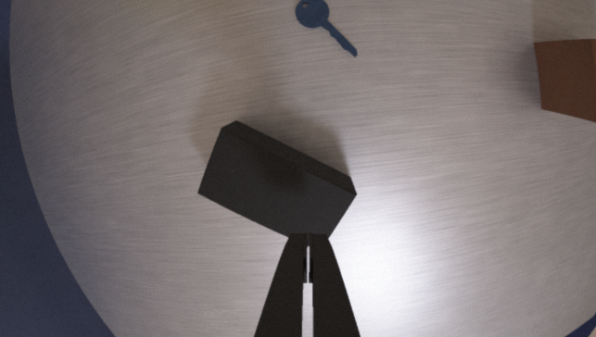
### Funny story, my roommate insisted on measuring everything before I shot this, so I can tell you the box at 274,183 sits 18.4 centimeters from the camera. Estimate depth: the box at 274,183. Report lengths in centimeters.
18.4

